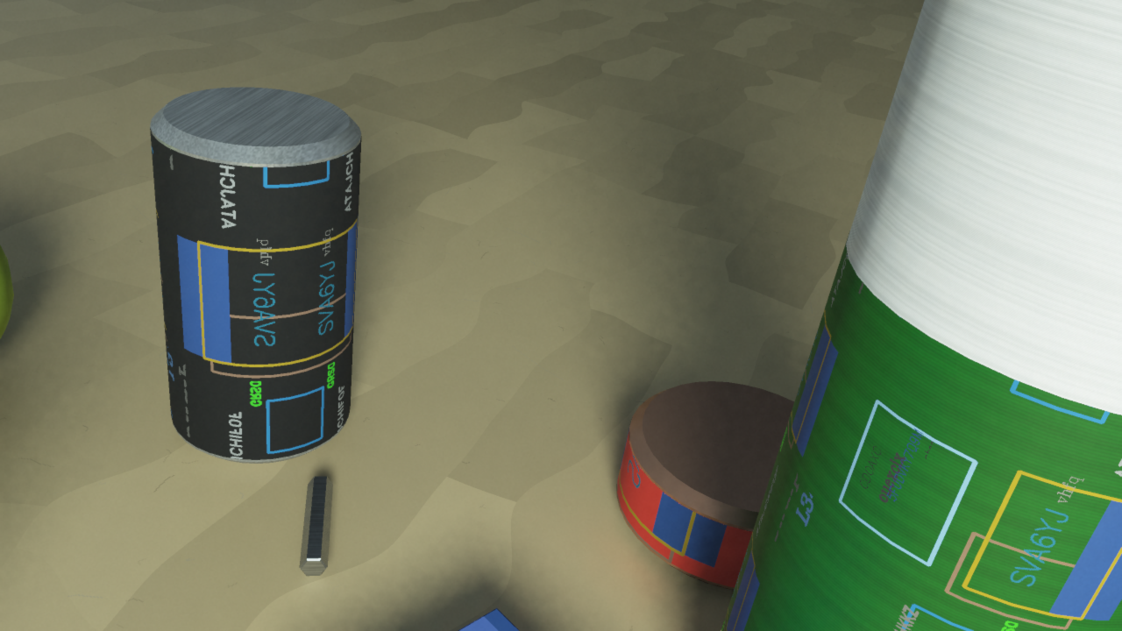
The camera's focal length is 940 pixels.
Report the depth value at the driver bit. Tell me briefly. The scene depth at the driver bit is 12.2 inches.
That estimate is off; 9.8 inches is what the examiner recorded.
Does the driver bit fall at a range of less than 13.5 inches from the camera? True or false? True.
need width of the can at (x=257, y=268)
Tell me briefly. In reality, the can at (x=257, y=268) is 2 inches wide.
